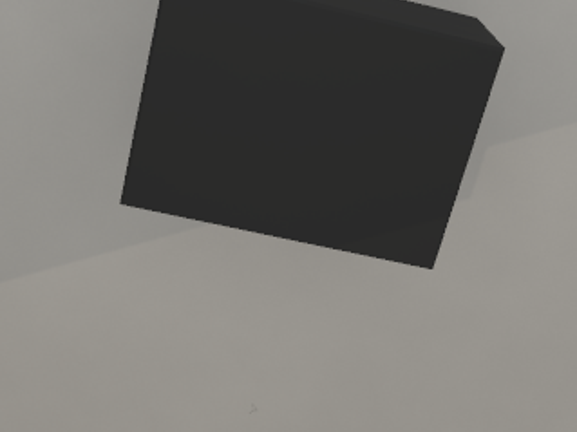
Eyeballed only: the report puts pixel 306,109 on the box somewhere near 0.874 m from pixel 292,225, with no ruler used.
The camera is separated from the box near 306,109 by 0.184 m.
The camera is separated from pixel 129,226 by 0.23 m.
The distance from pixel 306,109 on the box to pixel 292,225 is 0.027 m.
